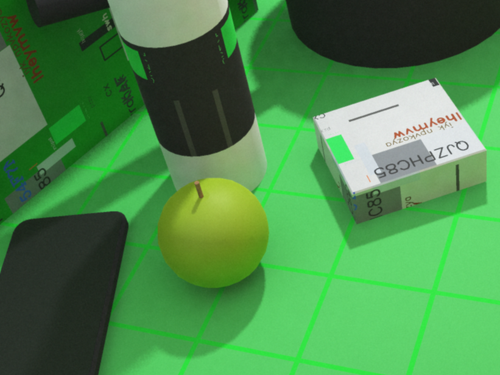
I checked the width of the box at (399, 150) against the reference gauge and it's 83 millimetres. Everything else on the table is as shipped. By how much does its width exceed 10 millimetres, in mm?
73

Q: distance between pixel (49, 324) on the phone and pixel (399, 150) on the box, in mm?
218

